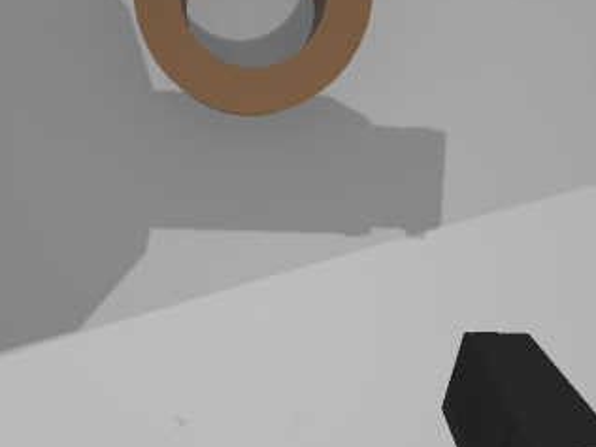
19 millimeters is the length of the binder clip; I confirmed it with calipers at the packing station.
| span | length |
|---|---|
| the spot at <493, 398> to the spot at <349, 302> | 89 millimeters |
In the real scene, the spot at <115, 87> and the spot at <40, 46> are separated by 26 millimeters, point to point.
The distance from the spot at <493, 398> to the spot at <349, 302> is 89 millimeters.
